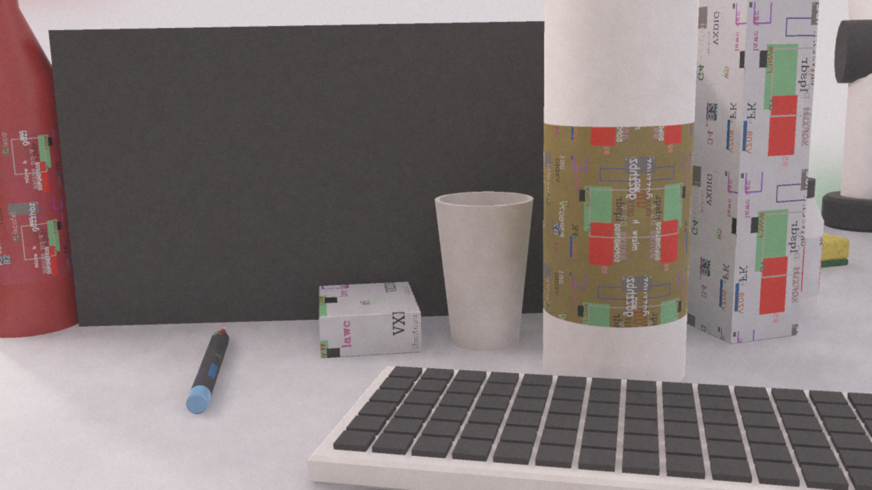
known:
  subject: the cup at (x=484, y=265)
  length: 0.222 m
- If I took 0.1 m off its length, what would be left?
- 0.122 m
